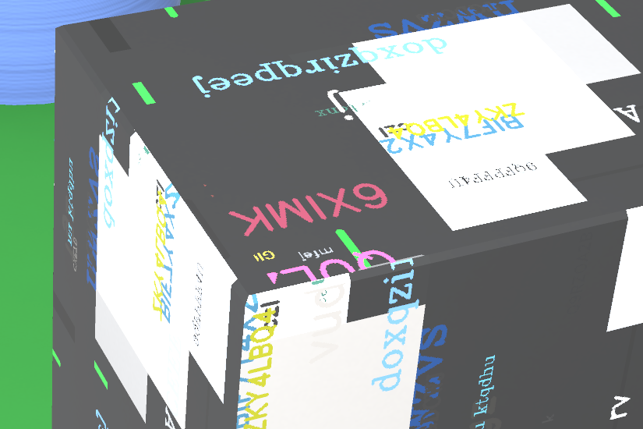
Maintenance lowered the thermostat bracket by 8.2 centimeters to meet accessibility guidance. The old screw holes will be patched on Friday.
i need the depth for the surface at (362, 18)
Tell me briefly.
Maybe 32.4 centimeters.
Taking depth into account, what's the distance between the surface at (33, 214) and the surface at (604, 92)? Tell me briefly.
approx 32.9 centimeters
